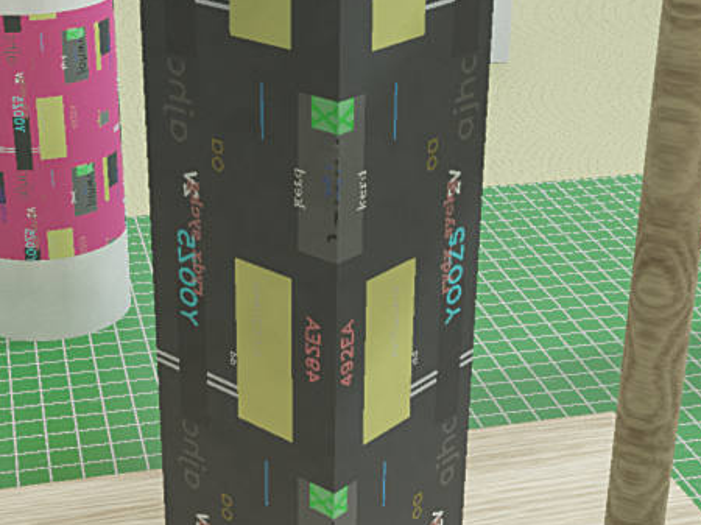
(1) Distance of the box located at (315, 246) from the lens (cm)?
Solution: about 37.5 centimeters
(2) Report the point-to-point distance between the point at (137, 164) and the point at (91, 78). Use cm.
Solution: about 215.9 centimeters
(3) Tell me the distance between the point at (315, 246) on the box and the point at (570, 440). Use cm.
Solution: about 21.2 centimeters
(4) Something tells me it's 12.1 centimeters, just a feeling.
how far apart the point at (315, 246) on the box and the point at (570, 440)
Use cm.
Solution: about 21.2 centimeters
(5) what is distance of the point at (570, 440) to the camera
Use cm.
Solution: about 54.8 centimeters
